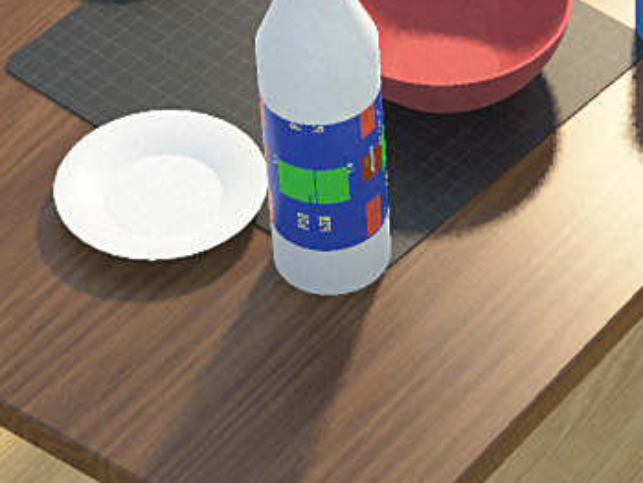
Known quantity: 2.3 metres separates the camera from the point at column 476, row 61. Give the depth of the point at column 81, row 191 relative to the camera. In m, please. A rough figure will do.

2.2 metres.

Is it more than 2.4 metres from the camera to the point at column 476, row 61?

No.

